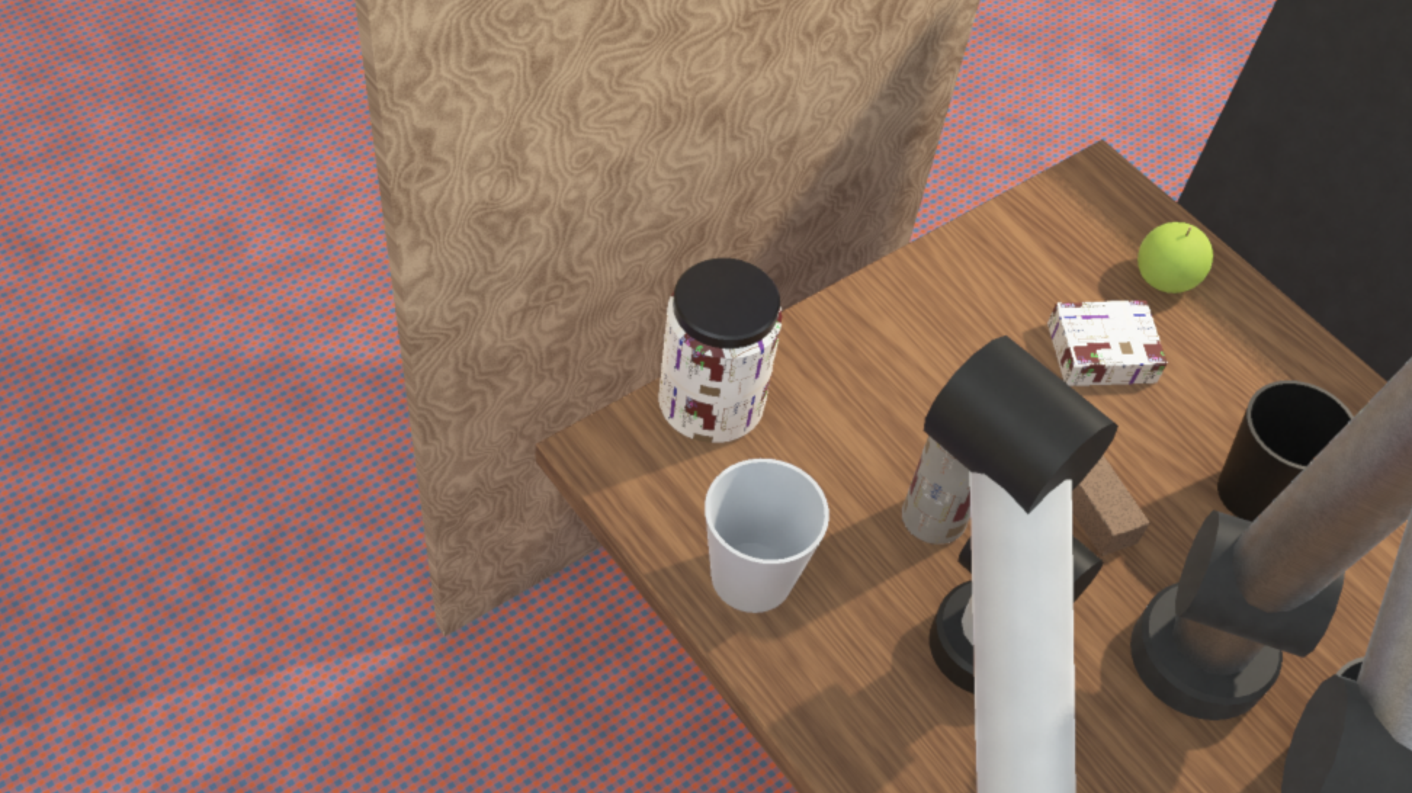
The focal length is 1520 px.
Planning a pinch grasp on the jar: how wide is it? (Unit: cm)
It measures about 9 cm.
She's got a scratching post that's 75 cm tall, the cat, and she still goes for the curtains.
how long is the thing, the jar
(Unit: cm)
I'd put the jar at 15 cm.
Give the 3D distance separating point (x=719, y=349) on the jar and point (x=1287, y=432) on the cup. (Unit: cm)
Straight line: 48 cm.
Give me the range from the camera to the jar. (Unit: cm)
It's about 116 cm away.
